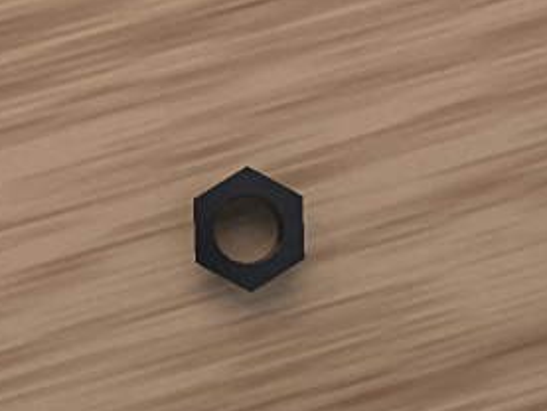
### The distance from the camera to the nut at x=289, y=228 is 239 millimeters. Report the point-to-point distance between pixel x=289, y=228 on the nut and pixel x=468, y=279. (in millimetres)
91

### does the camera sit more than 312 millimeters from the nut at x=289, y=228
No

